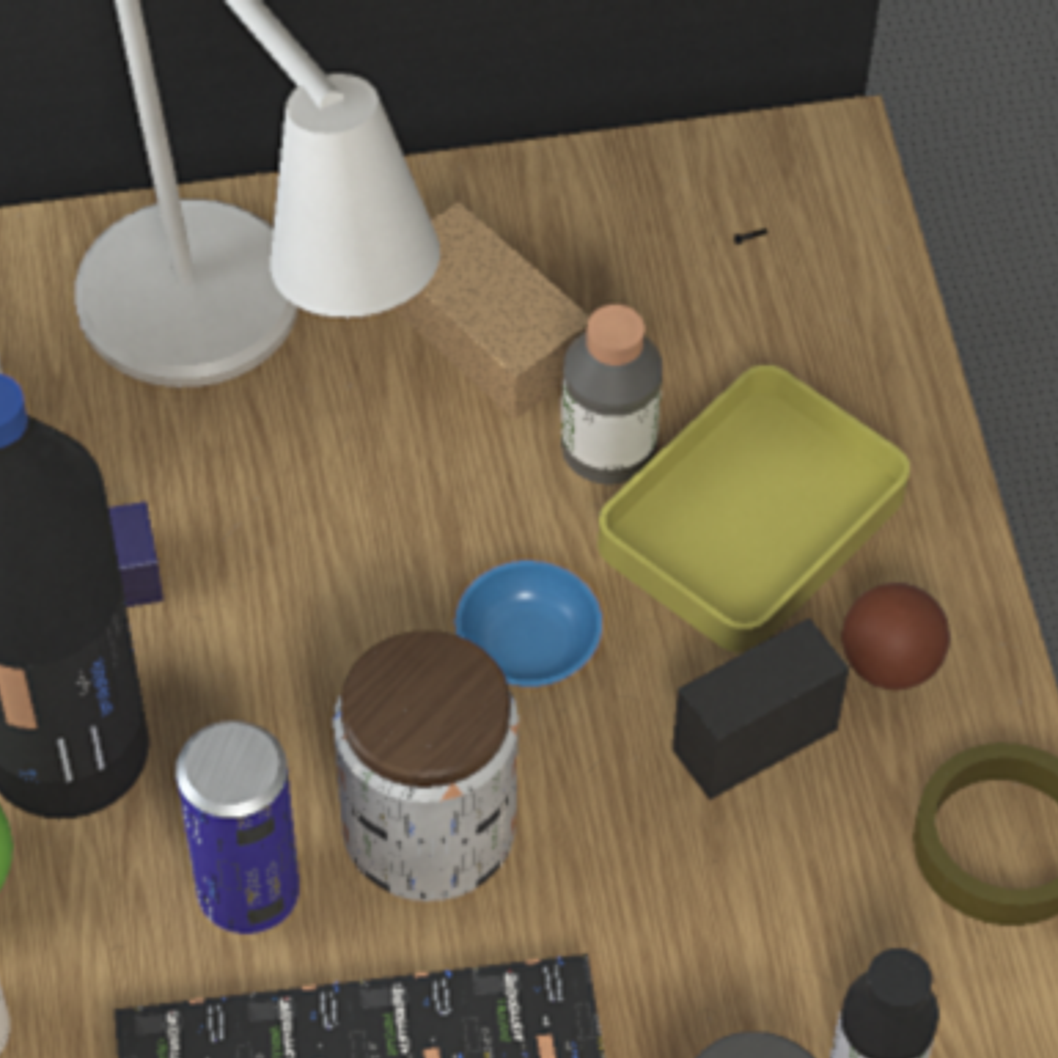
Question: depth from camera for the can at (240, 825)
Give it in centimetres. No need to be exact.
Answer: Depth: 152 centimetres.

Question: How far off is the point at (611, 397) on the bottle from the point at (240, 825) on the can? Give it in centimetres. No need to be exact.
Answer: They're about 34 centimetres apart.

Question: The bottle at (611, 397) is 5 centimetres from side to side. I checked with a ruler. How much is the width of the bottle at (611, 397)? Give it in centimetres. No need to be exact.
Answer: 5 centimetres

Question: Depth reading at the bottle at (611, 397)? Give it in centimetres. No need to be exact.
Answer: Depth: 170 centimetres.

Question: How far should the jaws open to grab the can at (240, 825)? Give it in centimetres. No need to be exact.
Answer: 5 centimetres wide.

